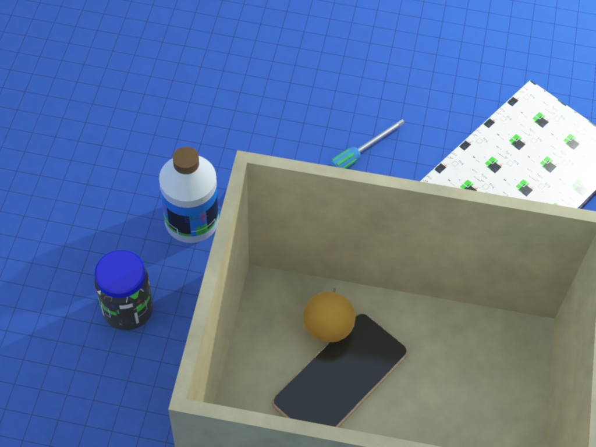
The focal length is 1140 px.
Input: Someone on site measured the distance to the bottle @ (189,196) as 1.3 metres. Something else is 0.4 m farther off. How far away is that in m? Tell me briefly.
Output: That comes to 1.7 m.
